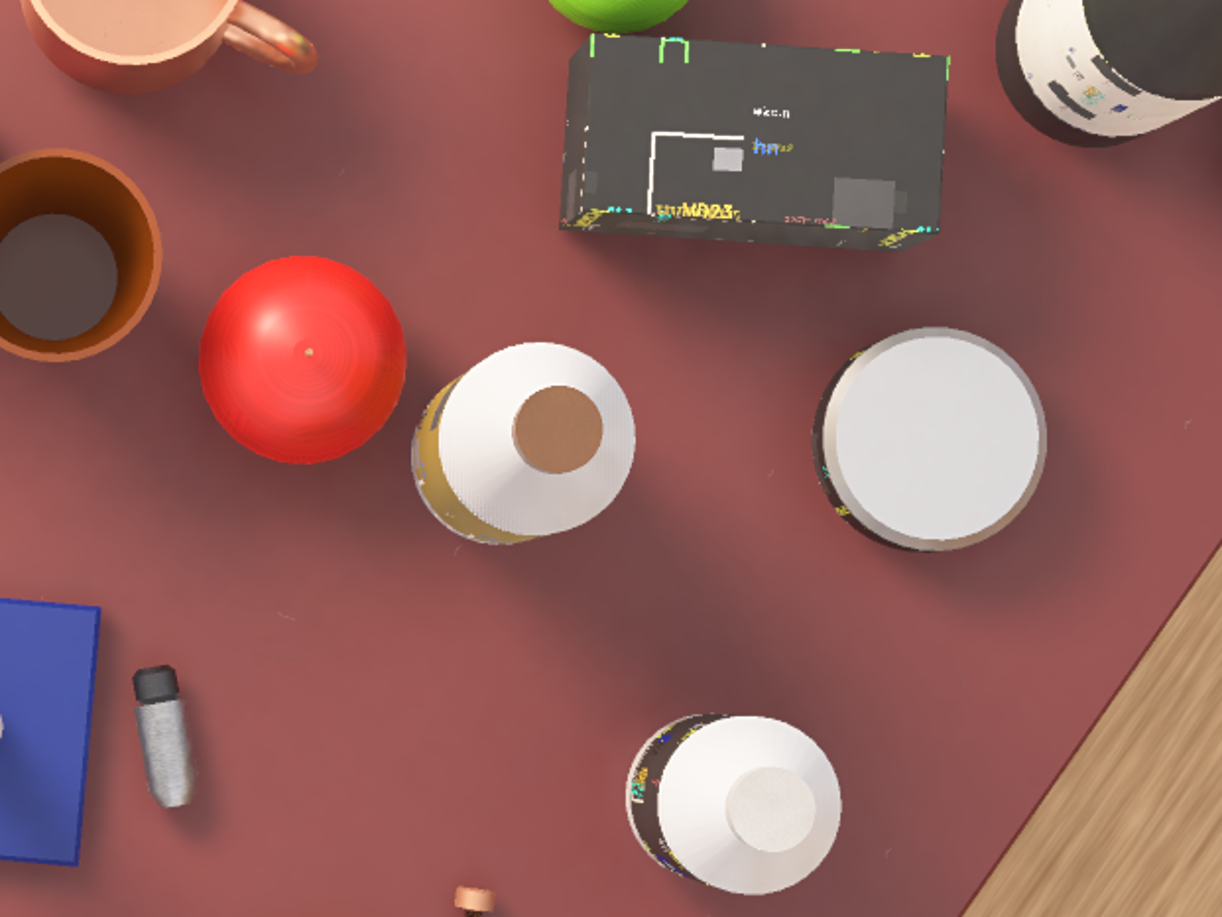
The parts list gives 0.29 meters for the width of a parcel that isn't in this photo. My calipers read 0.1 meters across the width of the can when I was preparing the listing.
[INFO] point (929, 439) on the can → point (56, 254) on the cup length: 0.39 meters.
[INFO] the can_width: 0.1 meters.
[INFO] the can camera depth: 2.01 meters.
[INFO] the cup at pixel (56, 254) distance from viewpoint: 2.05 meters.
